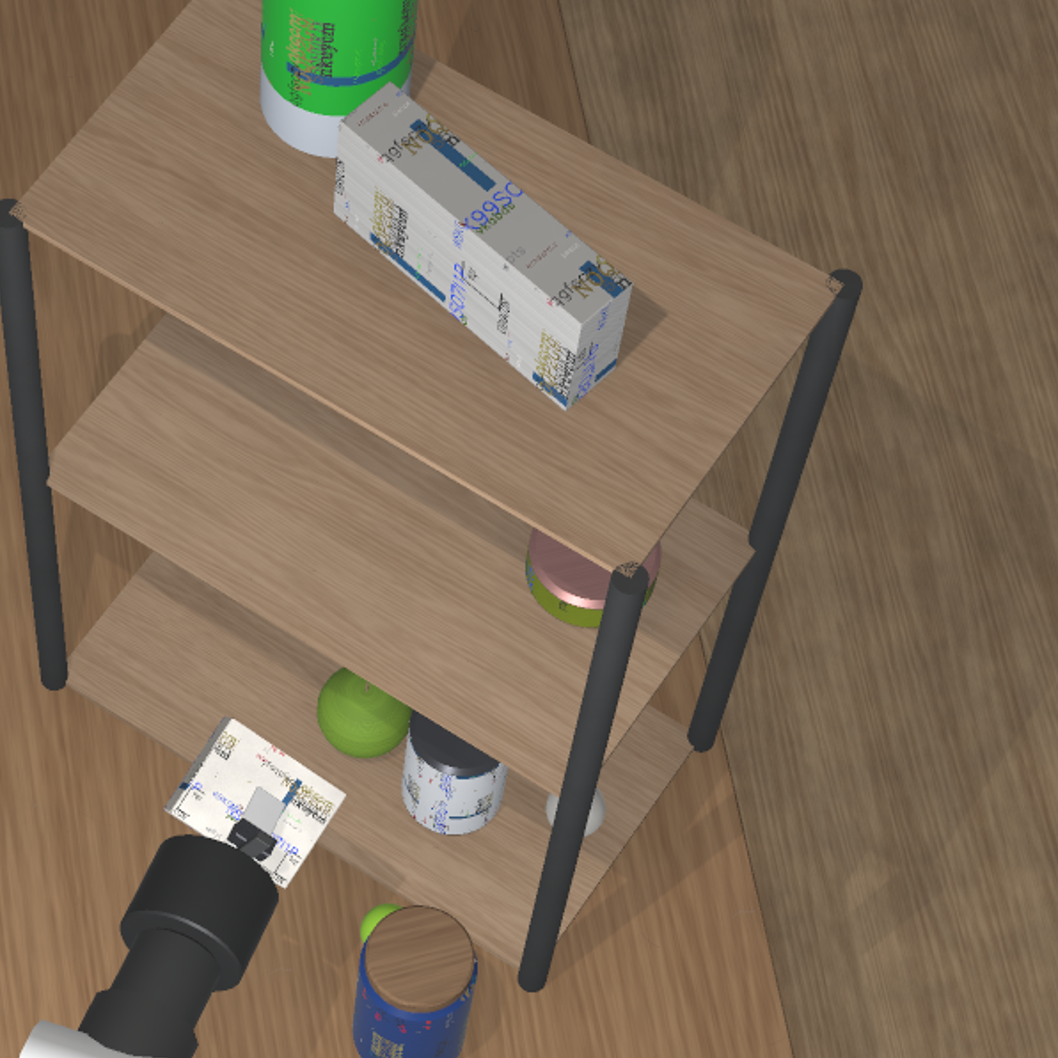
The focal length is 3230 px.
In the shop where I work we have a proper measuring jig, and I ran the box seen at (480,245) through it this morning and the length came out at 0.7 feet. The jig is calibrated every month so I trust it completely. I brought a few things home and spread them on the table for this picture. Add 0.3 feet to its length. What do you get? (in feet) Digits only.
1
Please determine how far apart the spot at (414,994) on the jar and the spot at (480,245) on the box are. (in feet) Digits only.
2
